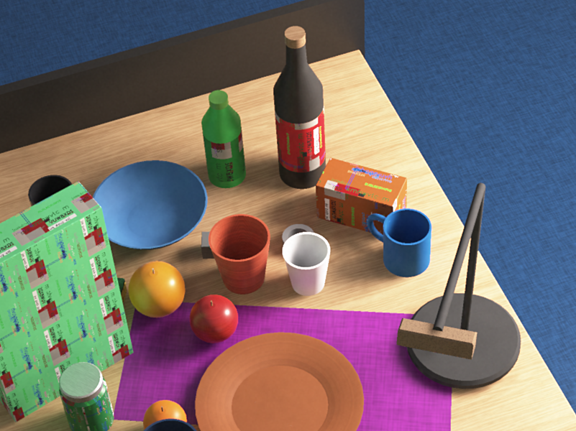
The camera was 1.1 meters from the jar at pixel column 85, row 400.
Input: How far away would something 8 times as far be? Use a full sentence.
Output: Going by the figure you gave, it's 8.8 meters.
